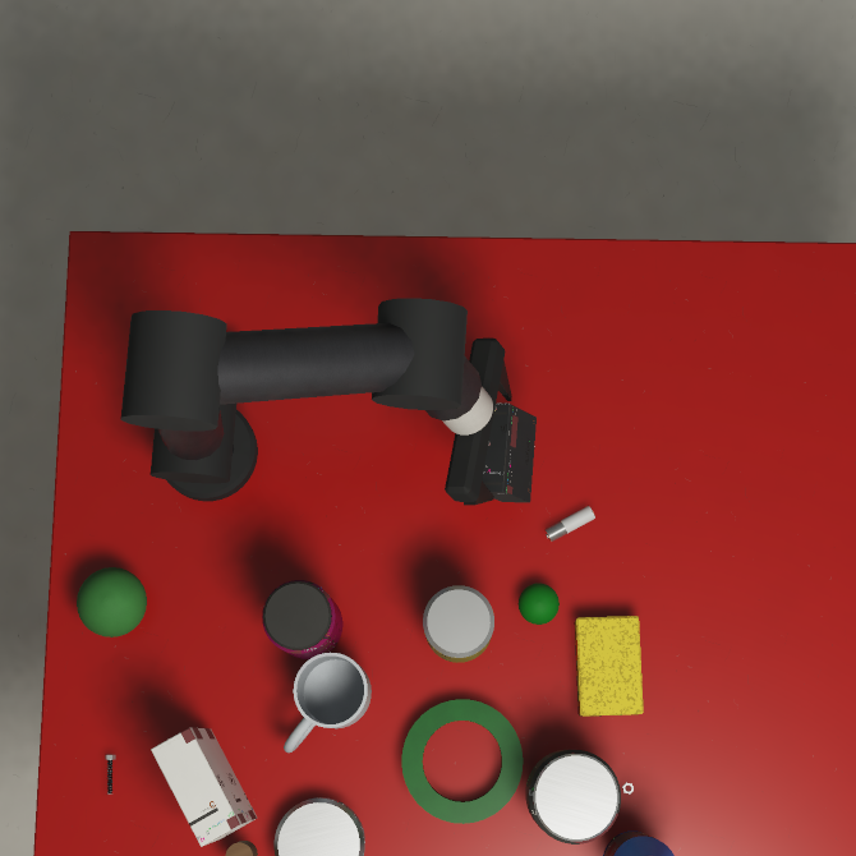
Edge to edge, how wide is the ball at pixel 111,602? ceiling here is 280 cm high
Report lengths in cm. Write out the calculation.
Distance ≈ 193.2 cm
Opposite edges: (77, 602), (146, 602)
Size in pixels = 146 − 77 = 69 px
Focal length ≈ 2030 px
Physical size = distance × size in pixels / focal length = 193.2 × 69 / 2030 = 6.6 cm
